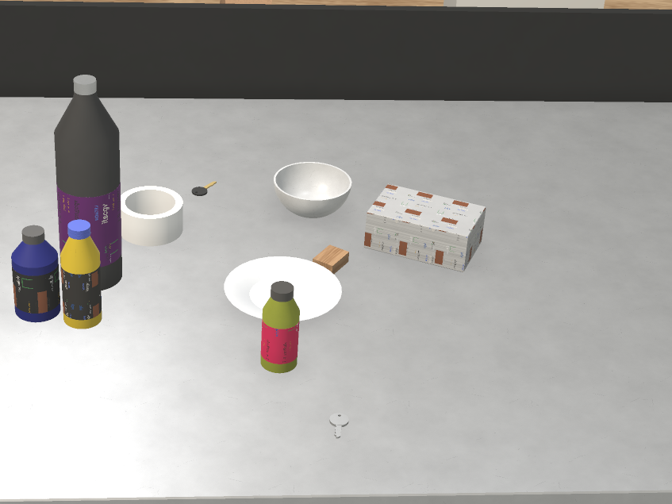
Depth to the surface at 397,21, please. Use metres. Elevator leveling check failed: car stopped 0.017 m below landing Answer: 2.57 m
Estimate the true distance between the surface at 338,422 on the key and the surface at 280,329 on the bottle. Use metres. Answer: 0.15 m
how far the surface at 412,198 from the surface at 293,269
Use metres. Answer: 0.23 m
